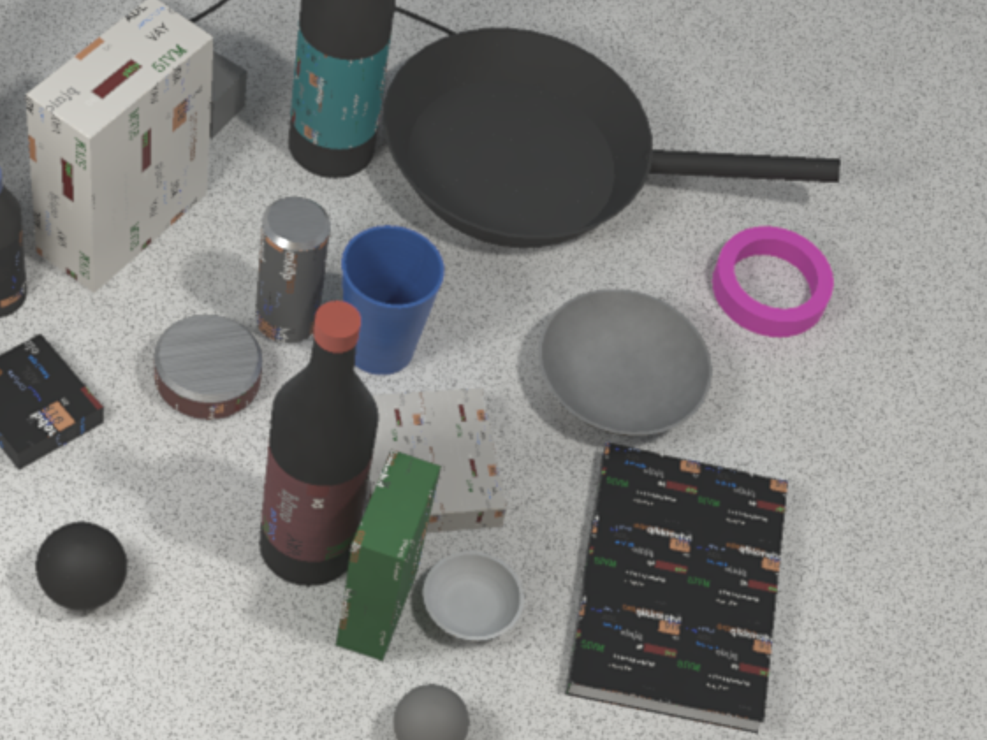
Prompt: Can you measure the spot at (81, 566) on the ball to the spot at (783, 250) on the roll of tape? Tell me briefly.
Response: Looks like 0.7 metres.

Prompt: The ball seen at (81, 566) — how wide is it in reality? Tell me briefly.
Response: Roughly 0.07 metres.

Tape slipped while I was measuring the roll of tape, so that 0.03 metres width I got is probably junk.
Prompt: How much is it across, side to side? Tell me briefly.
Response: The roll of tape: about 0.1 metres.

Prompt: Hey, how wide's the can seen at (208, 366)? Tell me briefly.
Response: Around 0.08 metres, I'd say.

